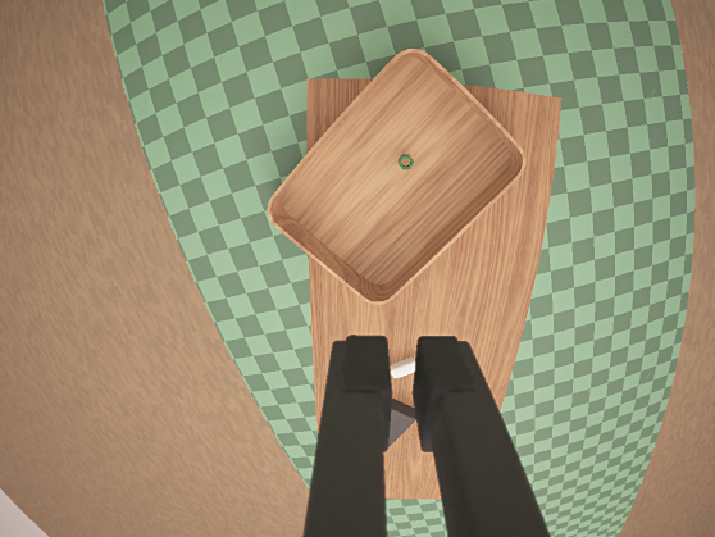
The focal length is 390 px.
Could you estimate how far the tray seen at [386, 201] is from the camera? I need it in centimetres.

36.1 cm

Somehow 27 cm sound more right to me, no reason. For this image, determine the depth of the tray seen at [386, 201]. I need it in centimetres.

36.1 cm

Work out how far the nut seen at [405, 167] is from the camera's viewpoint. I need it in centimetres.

34 cm

